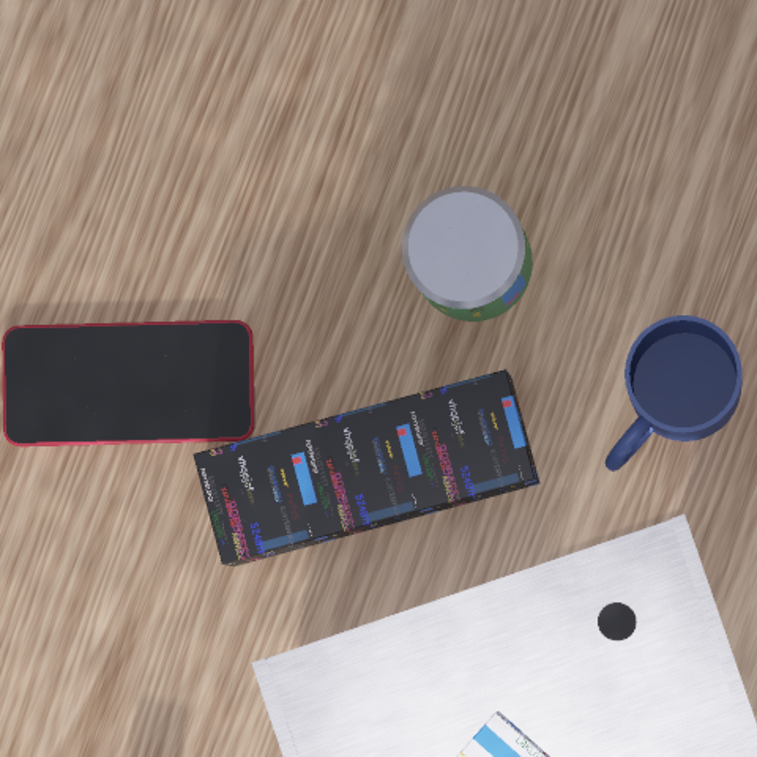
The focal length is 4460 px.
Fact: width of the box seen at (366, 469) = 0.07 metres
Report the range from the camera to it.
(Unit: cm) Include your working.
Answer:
Actual size = 7.0 cm (given)
Endpoints: (351, 412), (381, 525)
Size in pixels = √((381 − 351)² + (525 − 412)²) = 117 px
Depth = focal length × actual size ÷ size in pixels = 4460 × 7.0 ÷ 117 = 266.8 cm
